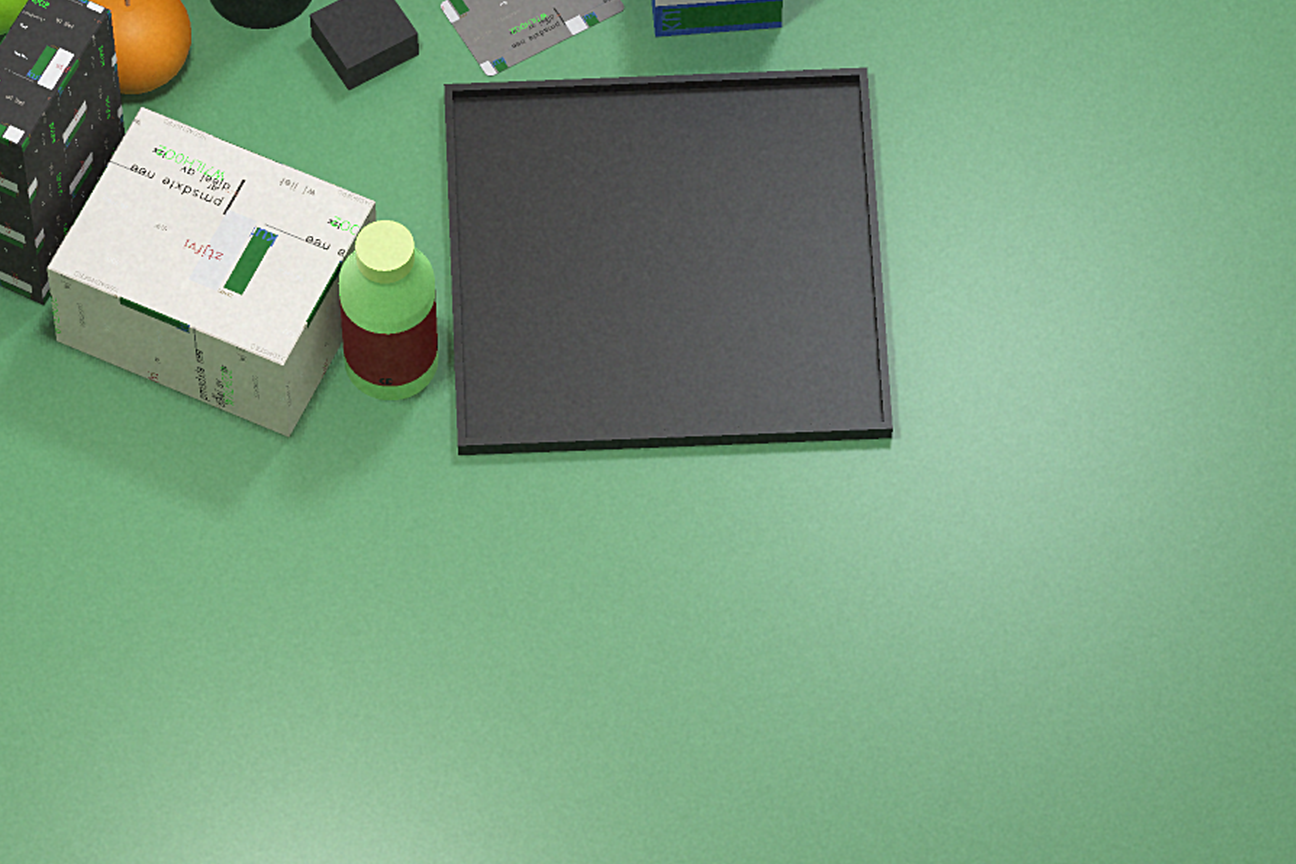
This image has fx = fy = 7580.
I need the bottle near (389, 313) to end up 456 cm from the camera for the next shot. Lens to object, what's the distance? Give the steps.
True size ≈ 4.9 cm
Edges: (341, 312), (435, 308)
Apparent size = √((435 - 341)² + (312 - 308)²) = 94 px
Depth = focal length · true size / apparent size = 7580 · 4.9 / 94 = 395.1 cm
